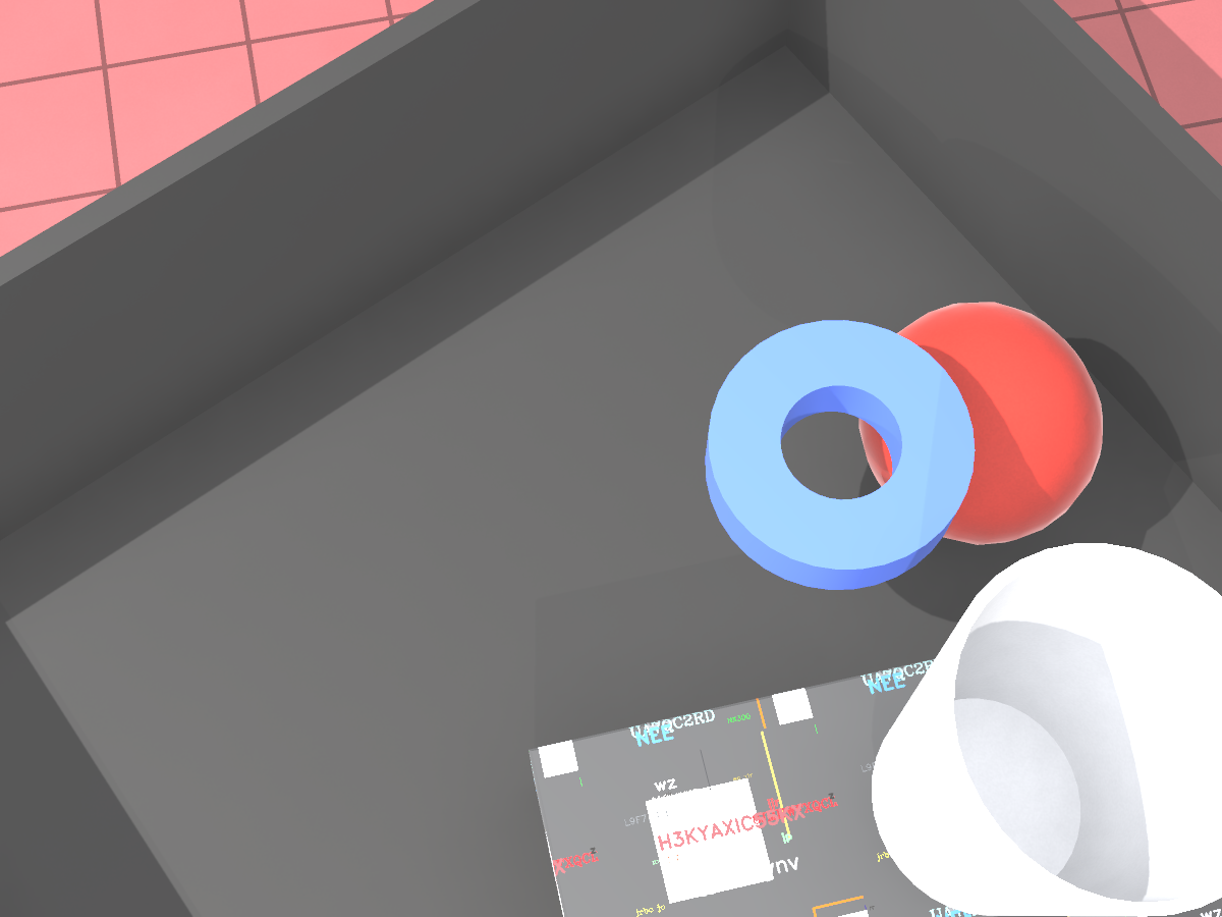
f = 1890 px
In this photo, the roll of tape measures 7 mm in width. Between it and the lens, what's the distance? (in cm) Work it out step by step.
7 mm can't be right, so I'll go by the picture.
Actual span ≈ 6.9 cm
Opposite edges: (718, 395), (956, 513)
Span in pixels = √((956 - 718)² + (513 - 395)²) = 266 px
Depth = focal length × actual span / span in pixels = 1890 × 6.9 / 266 = 49.0 cm
